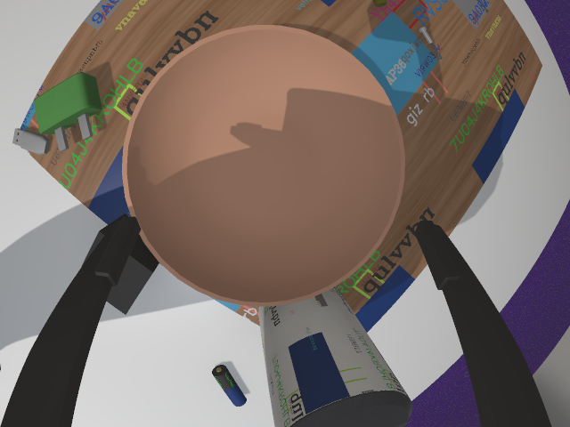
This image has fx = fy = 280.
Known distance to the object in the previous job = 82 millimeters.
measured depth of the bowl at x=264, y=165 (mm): 175
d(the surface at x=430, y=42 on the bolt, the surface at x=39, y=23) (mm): 316
